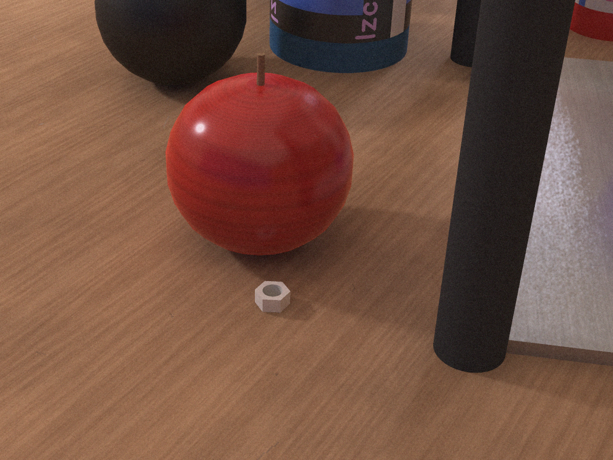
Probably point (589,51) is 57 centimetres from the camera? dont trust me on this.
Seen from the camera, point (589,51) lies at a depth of 48.1 centimetres.
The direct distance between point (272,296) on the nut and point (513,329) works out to 7.4 centimetres.
